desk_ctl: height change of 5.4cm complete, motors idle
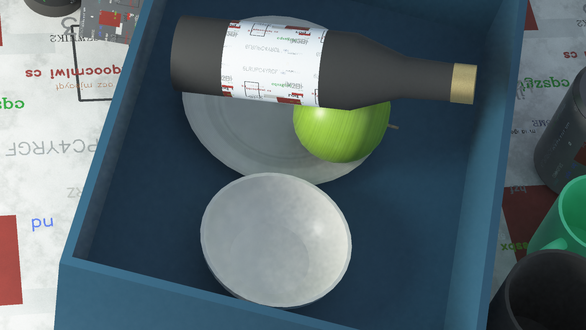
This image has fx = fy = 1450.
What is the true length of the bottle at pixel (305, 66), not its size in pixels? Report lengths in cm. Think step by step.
Distance ≈ 109.5 cm
Opposite edges: (171, 52), (475, 84)
Size in the image = √((475 − 171)² + (84 − 52)²) = 306 px
Actual size = distance × size in the image / focal length = 109.5 × 306 / 1450 = 23.1 cm
